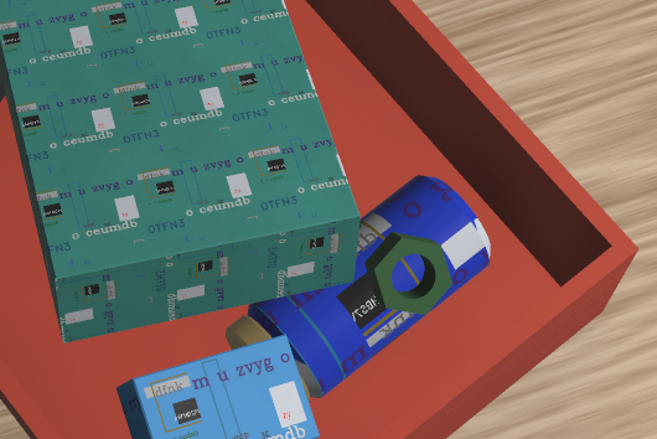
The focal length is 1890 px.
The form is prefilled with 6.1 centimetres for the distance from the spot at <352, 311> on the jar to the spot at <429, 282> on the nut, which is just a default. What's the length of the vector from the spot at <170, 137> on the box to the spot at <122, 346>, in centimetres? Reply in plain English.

Looks like 18.2 centimetres.

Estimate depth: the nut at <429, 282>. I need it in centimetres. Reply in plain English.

Maybe 101.9 centimetres.

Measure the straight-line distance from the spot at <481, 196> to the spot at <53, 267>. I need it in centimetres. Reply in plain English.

Just about 30.9 centimetres.

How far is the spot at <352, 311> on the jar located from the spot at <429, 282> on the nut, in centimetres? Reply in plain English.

Straight line: 4.4 centimetres.

